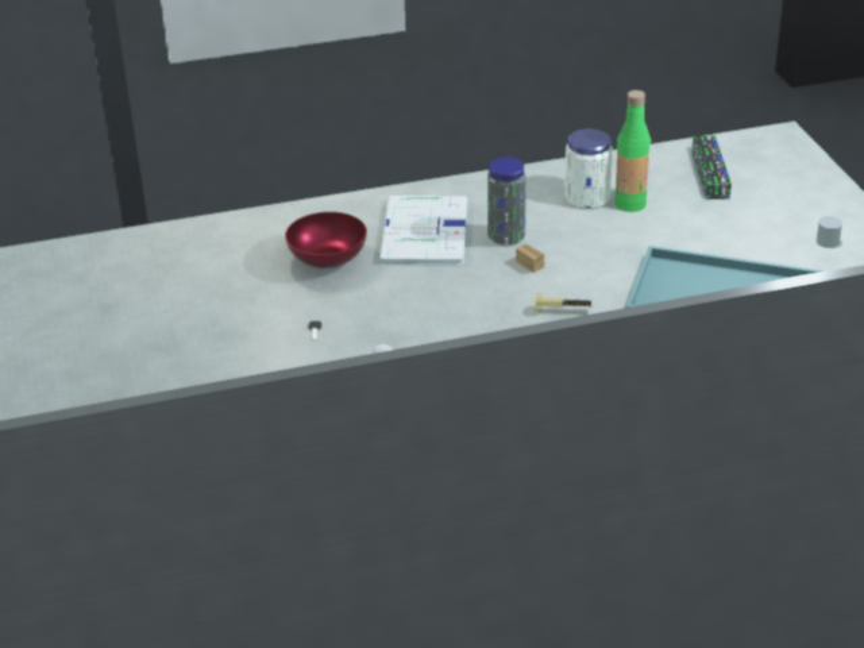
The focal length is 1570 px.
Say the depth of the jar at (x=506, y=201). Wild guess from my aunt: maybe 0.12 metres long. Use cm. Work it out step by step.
Physical size ~ 15.8 cm
Edge pixels: (506, 158), (506, 245)
Apparent size = 245 - 158 = 87 px
Distance = focal length * physical size / apparent size = 1570 * 15.8 / 87 = 285.1 cm
